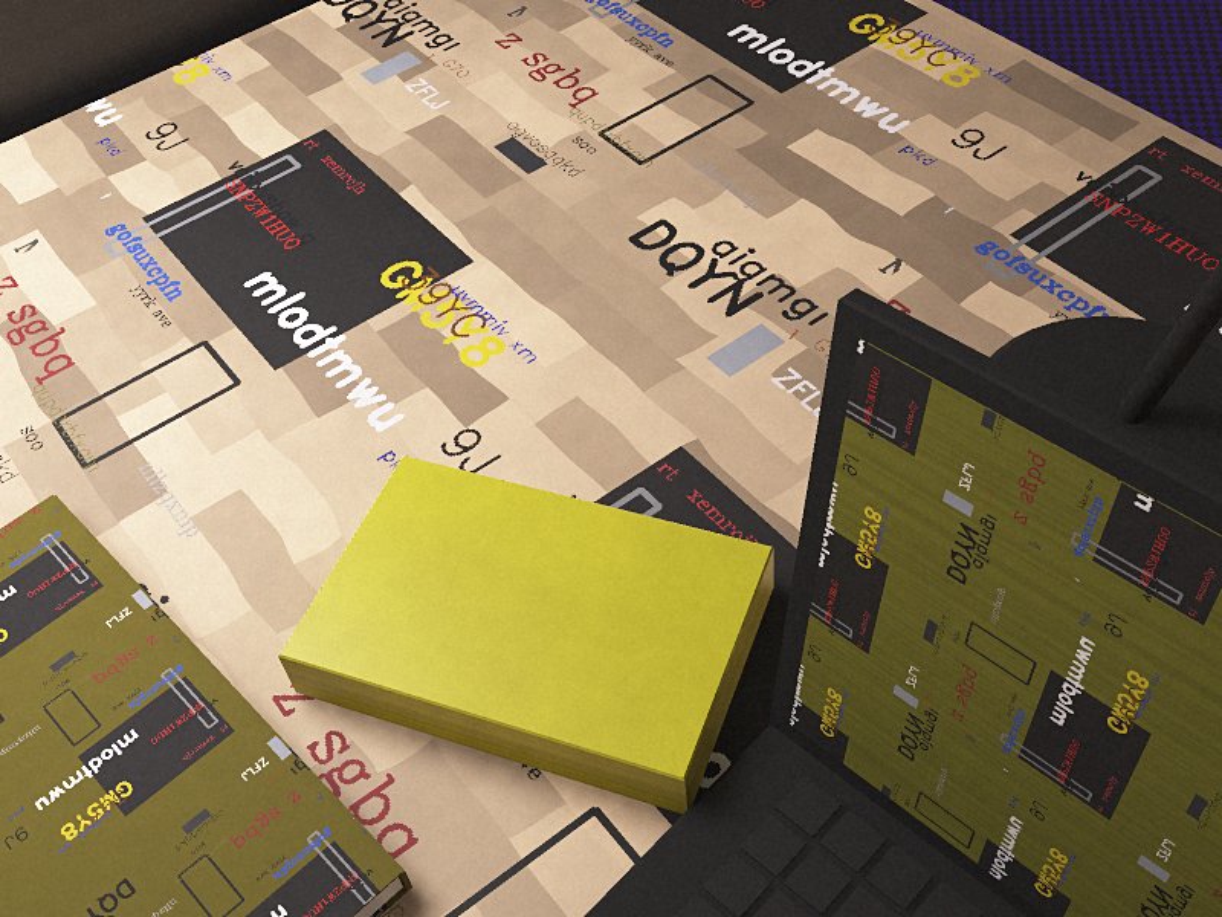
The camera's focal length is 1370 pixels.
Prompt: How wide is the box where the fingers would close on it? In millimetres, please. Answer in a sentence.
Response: The width of the box is 108 millimeters.

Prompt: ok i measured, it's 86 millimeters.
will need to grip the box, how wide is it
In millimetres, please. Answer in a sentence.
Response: The box measures 86 millimeters across.

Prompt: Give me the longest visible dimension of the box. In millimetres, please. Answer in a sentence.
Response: The true length of the box, not its pixel size, is 131 millimeters.

